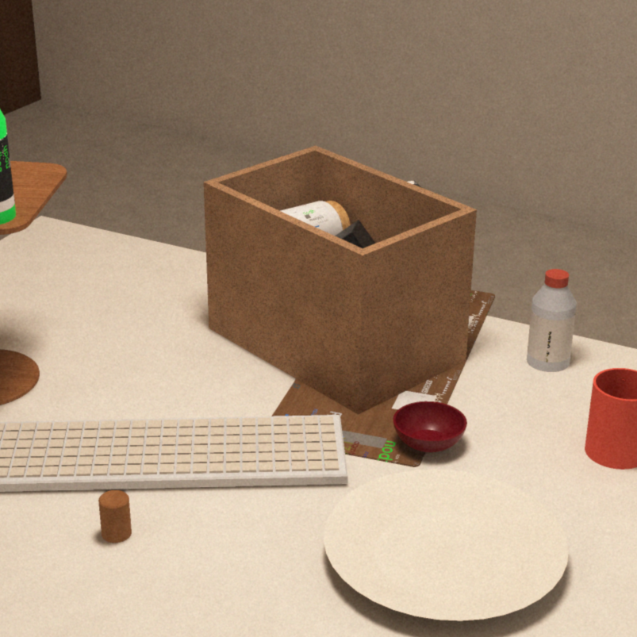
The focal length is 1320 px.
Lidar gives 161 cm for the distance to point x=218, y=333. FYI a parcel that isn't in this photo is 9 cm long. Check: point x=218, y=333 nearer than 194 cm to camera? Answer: Yes.
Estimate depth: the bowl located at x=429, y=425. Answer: The camera sees the bowl located at x=429, y=425 at a depth of 142 cm.
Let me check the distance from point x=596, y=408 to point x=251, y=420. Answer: A string stretched from point x=596, y=408 to point x=251, y=420 would measure 36 cm.
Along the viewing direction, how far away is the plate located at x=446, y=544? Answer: The plate located at x=446, y=544 has a depth from the camera of 125 cm.
